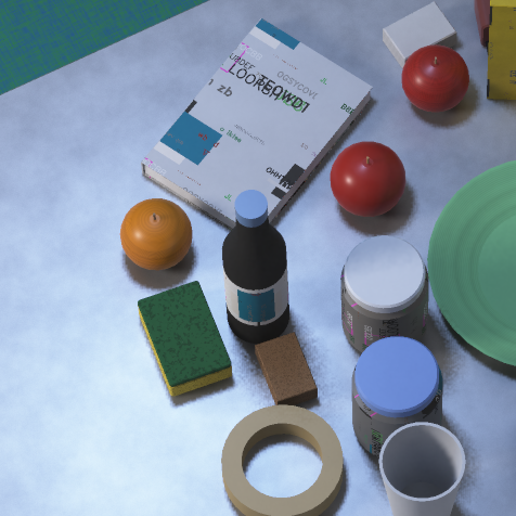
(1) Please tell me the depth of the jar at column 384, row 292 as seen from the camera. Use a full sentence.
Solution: The depth at the jar at column 384, row 292 is 3.95 metres.
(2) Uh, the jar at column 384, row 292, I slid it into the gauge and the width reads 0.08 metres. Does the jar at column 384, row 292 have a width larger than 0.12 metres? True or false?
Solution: false
